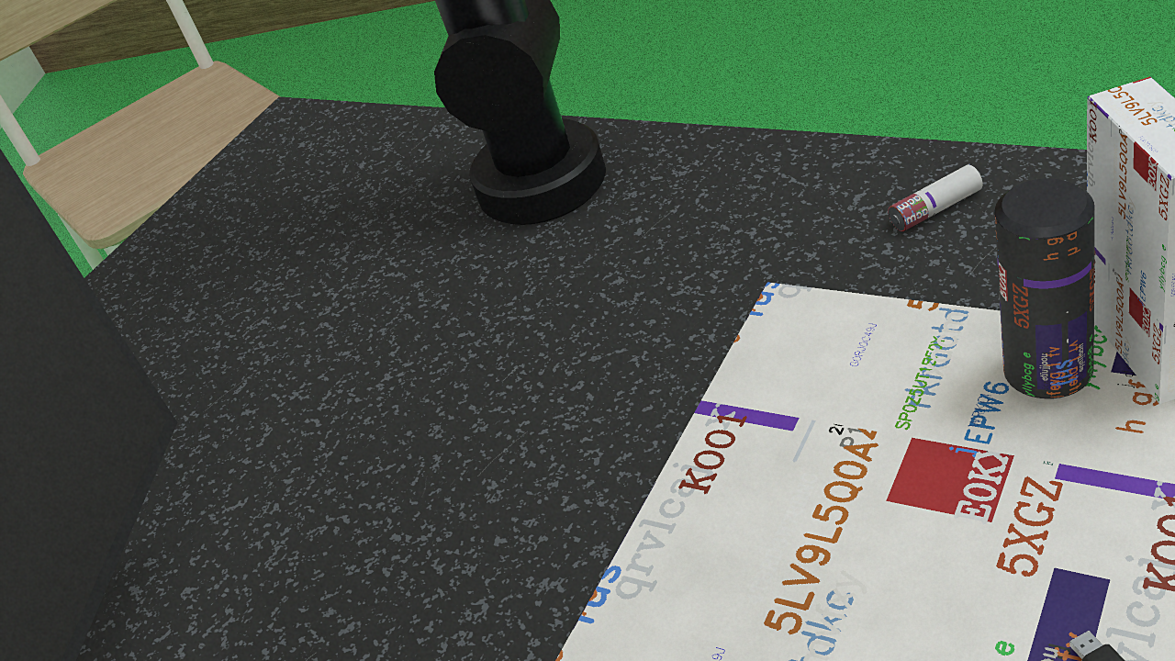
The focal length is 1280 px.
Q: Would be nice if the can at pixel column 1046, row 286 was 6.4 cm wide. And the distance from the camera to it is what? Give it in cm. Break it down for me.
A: Real size: about 5.2 cm
Edge pixels: (999, 288), (1093, 288)
Size in pixels = 1093 - 999 = 94 px
Distance from the camera = focal length * real size / size in pixels = 1280 * 5.2 / 94 = 70.8 cm
